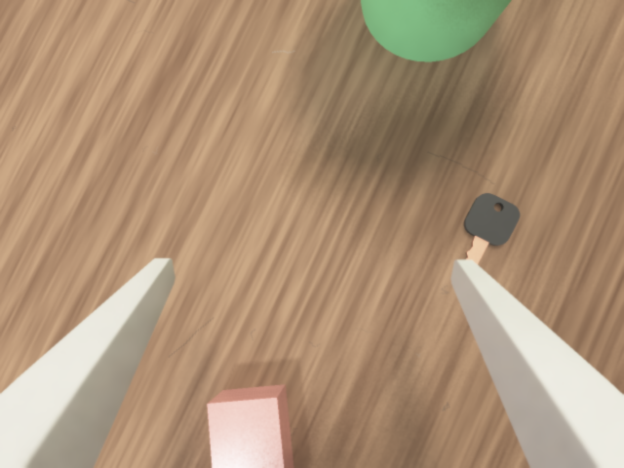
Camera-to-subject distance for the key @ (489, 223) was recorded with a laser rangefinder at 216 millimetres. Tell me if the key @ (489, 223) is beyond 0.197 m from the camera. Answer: Yes
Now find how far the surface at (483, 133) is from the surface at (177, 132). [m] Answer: 0.174 m
